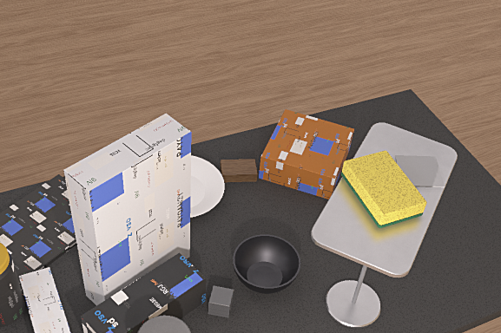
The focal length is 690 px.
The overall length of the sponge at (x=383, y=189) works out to 4 inches.
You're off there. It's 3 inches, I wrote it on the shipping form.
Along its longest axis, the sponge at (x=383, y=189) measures 3 inches.
